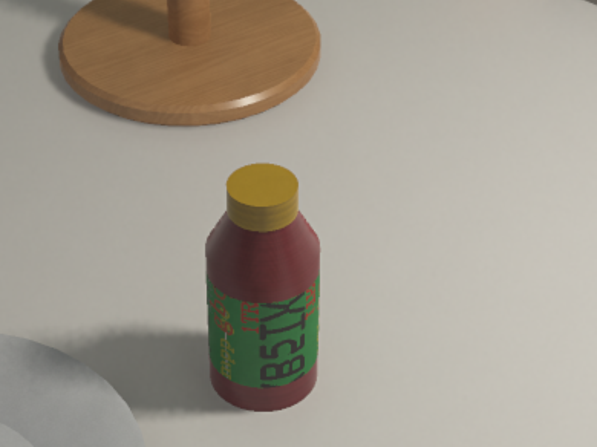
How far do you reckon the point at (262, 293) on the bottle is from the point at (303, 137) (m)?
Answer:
They're about 0.22 m apart.
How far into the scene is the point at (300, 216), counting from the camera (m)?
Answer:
0.62 m.
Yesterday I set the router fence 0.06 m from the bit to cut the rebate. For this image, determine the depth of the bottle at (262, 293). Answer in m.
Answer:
I'd estimate 0.61 m.
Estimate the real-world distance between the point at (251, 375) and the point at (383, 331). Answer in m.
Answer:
Roughly 0.08 m in a straight line.
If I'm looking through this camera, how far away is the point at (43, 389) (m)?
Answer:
Depth: 0.65 m.
